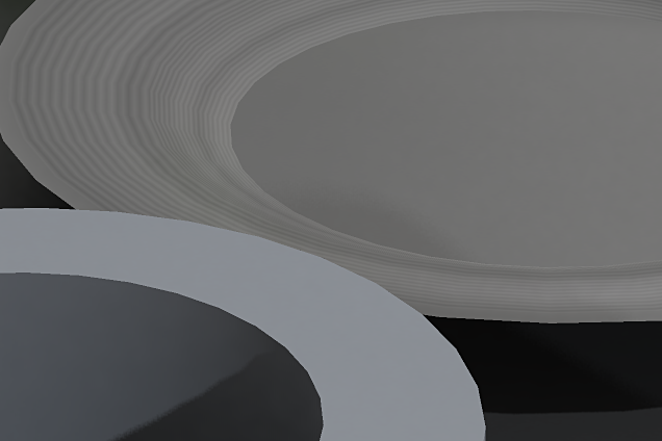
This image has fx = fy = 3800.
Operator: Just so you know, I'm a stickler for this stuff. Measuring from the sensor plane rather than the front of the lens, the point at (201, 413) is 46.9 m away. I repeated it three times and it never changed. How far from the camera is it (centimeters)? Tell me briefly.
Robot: That 46.9 m doesn't fit this picture. I'd estimate 46.9 centimeters.
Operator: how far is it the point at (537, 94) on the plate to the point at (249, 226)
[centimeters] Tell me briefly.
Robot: That's roughly 8 centimeters.
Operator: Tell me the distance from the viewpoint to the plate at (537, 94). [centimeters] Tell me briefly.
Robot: Somewhere near 62.8 centimeters.
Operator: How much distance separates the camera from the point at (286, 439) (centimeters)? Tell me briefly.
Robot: Depth: 45.7 centimeters.
